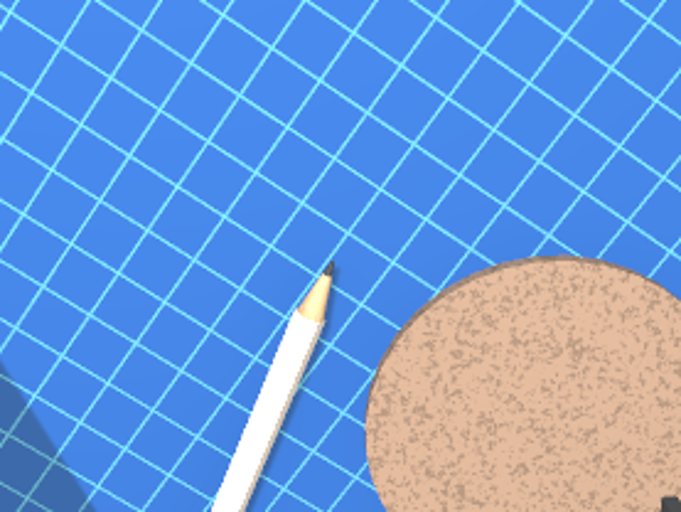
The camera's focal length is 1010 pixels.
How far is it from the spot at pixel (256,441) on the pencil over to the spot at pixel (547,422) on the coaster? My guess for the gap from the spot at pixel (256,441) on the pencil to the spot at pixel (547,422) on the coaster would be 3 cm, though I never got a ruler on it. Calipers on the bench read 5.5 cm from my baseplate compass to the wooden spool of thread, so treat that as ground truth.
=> approximately 7.4 cm
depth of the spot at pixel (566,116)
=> approximately 24.1 cm
